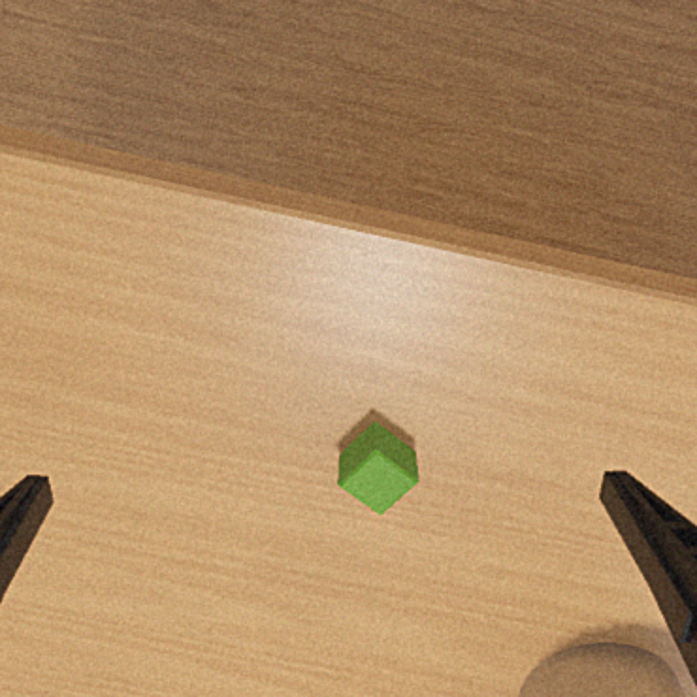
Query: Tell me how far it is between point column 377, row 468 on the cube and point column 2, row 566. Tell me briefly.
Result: My estimate is 15.3 cm.
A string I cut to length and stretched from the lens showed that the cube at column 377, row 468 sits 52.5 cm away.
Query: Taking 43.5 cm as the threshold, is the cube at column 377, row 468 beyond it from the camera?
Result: Yes.
